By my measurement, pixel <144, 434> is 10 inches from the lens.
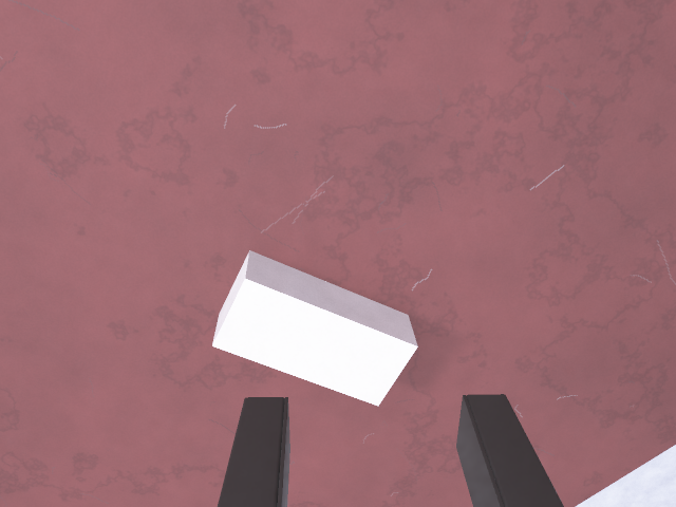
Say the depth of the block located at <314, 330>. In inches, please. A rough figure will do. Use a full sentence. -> The range from the camera to the block located at <314, 330> is 8 inches.
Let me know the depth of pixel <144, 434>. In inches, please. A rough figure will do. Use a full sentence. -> Along the camera's viewing axis, pixel <144, 434> is 10 inches out.
